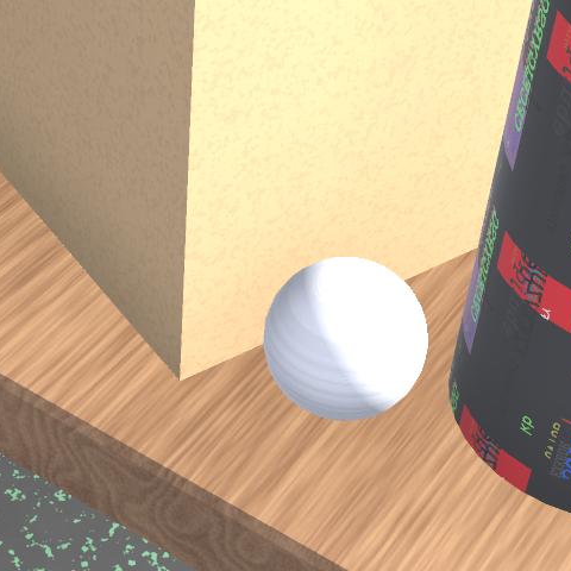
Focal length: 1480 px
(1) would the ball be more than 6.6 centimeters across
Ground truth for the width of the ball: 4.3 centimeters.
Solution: No
